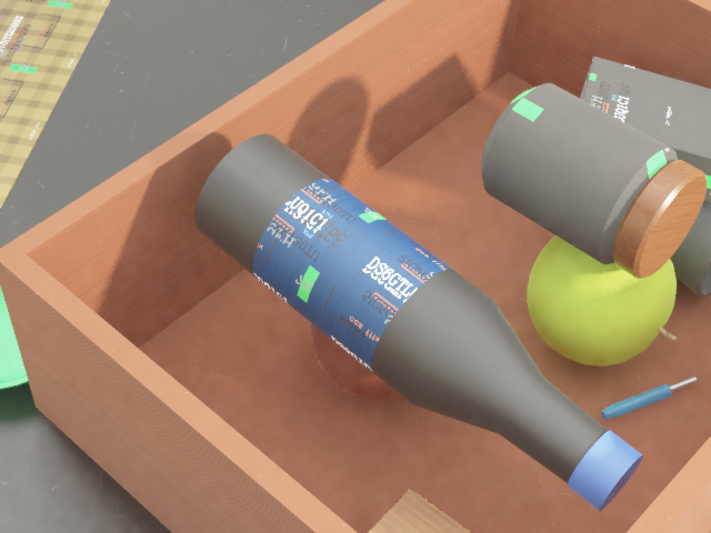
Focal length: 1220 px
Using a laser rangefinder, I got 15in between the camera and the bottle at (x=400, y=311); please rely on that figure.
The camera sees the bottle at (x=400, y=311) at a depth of 15in.
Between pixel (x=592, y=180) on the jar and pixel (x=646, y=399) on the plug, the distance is 4in.
